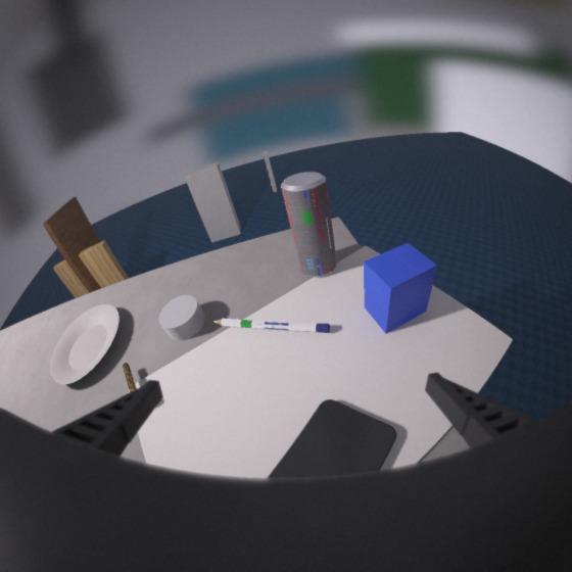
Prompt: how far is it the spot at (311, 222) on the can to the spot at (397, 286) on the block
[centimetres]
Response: 13 centimetres

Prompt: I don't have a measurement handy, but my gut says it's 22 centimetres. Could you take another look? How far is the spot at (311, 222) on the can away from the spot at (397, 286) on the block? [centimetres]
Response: 13 centimetres

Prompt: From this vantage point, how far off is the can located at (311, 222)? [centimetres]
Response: 30 centimetres

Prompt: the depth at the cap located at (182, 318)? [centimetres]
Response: 32 centimetres

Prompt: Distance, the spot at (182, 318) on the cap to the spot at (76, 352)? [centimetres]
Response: 24 centimetres

